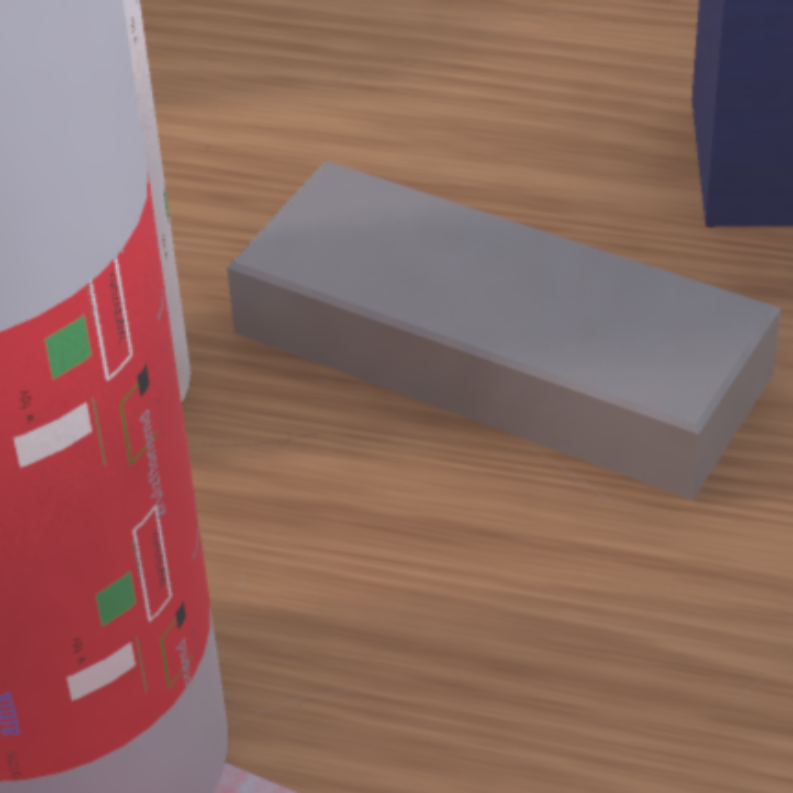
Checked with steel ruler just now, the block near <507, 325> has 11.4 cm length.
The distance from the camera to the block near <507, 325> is 46.3 cm.
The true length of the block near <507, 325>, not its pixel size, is 11.4 cm.
